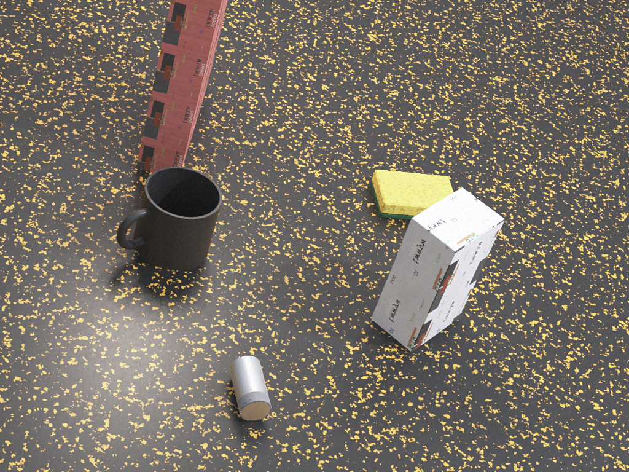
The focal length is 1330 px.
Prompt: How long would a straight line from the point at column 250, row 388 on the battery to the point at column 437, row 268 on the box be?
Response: about 0.24 meters

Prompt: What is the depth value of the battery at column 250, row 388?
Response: about 1.36 meters

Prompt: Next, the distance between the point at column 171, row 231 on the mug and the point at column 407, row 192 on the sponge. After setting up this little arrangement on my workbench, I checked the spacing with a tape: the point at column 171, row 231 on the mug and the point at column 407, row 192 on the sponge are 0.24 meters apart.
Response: 0.24 meters

